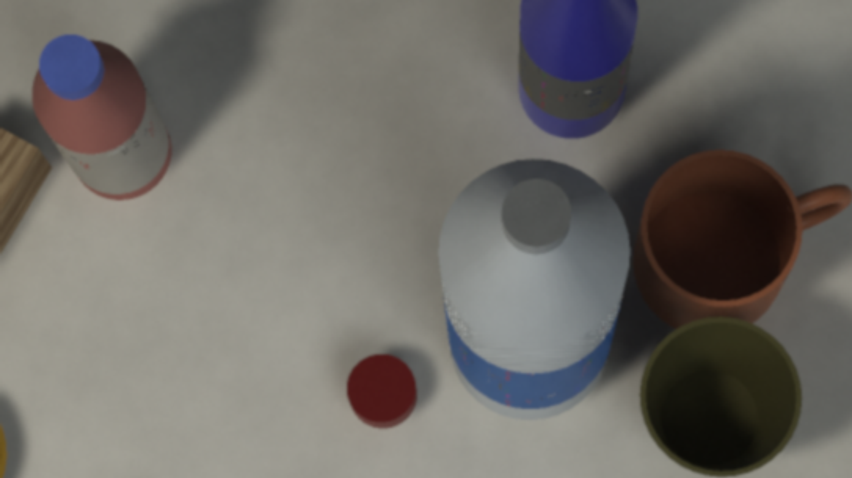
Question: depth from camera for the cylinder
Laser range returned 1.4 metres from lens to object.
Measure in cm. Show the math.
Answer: Distance = 140.0 cm (your figure)
There's nothing to calculate: the depth is 140.0 cm.
